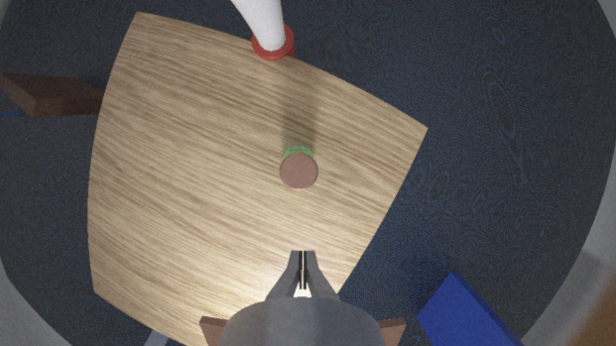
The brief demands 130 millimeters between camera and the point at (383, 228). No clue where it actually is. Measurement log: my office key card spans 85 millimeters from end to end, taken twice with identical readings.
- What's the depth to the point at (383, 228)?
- 1317 millimeters
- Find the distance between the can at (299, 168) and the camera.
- 388 millimeters
